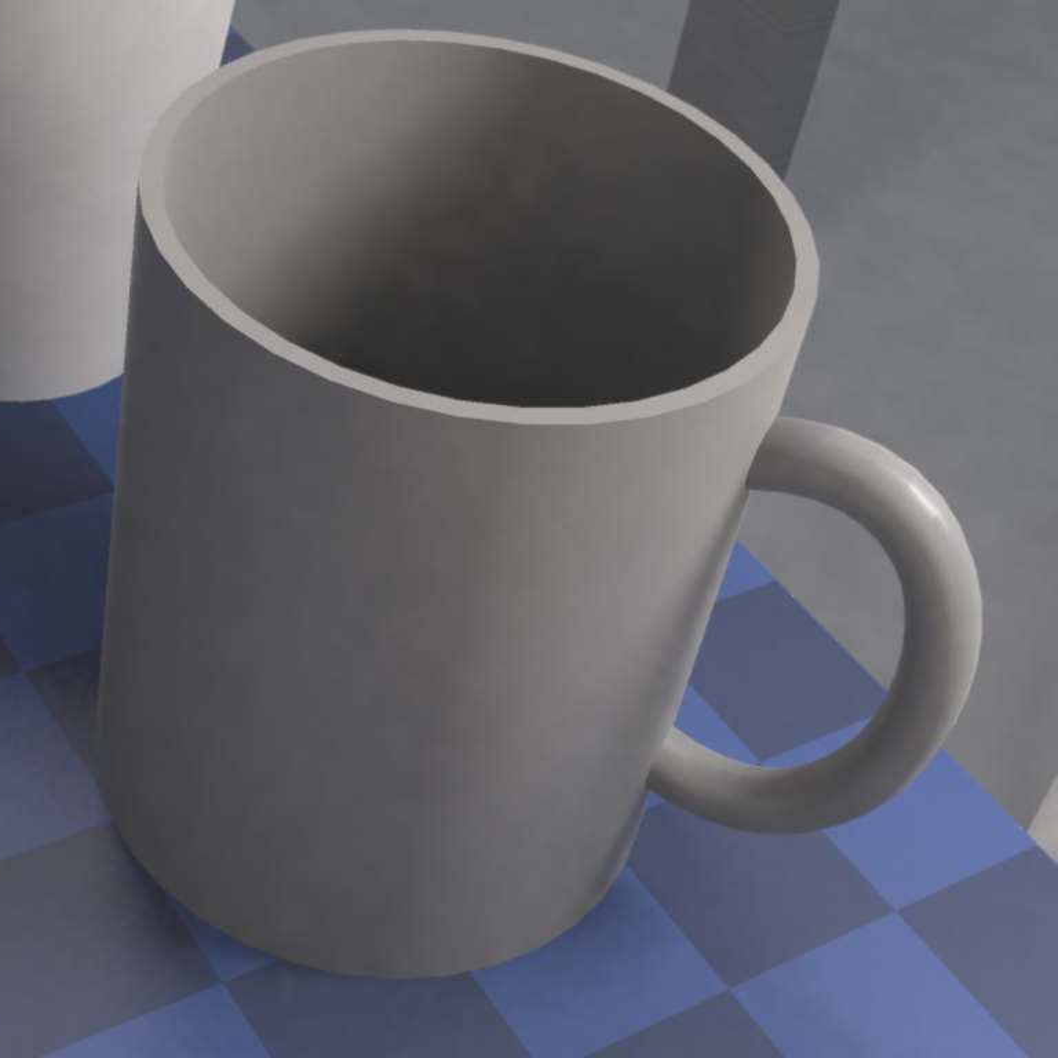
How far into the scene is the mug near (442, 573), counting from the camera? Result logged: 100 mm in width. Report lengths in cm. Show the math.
Actual span = 10.0 cm (given)
Edges: (114, 481), (967, 547)
Span in pixels = sqrt((967 - 114)^2 + (547 - 481)^2) = 856 px
Focal length: about 2180 px
Depth = focal length * actual span / span in pixels = 2180 * 10.0 / 856 = 25.5 cm
